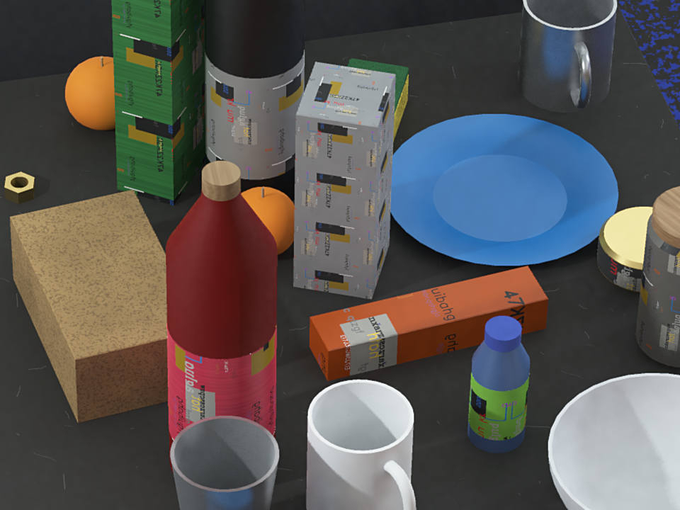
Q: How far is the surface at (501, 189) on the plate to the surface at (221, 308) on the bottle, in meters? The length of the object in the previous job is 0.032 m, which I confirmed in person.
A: 0.51m
